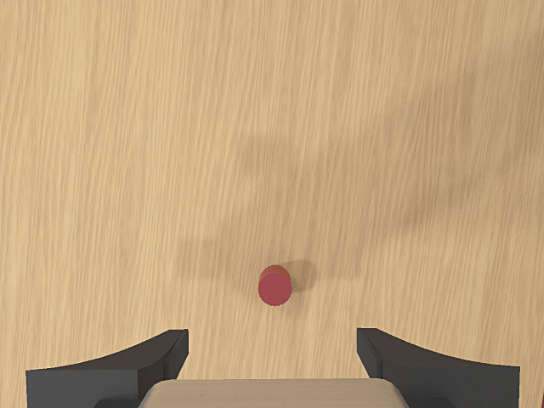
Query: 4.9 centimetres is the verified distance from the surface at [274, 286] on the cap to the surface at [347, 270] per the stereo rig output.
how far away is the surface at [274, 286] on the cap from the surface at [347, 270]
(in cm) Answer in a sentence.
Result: The vector from the surface at [274, 286] on the cap to the surface at [347, 270] has a length of 4.9 centimetres.
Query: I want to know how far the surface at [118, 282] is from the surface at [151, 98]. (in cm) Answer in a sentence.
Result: The straight-line distance between the surface at [118, 282] and the surface at [151, 98] is 11.5 centimetres.
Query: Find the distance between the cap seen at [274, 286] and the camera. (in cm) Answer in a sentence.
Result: In camera coordinates, the cap seen at [274, 286] has a depth of 21.4 centimetres.
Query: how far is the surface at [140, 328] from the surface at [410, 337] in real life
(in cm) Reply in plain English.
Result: Straight-line distance, the surface at [410, 337] to the surface at [140, 328]: 16.7 centimetres.
